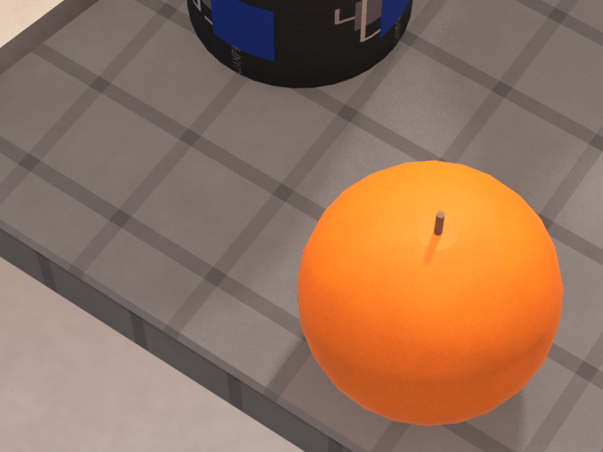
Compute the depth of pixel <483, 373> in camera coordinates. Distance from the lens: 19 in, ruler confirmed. 19 in.
